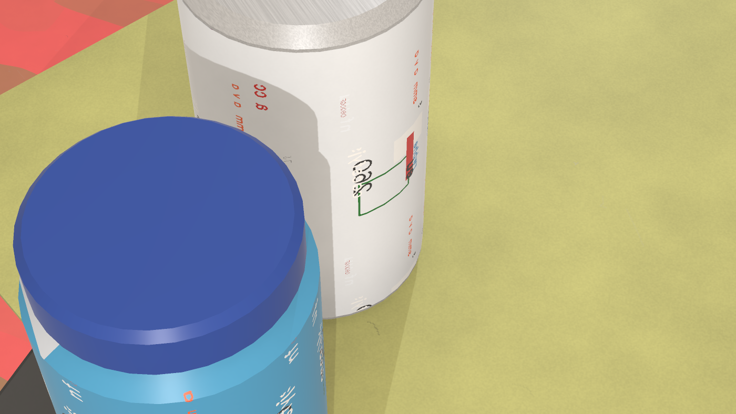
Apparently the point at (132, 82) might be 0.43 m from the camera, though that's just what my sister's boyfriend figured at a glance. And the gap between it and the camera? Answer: I'd say 0.472 m.
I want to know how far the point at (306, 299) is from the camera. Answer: The depth is 0.285 m.
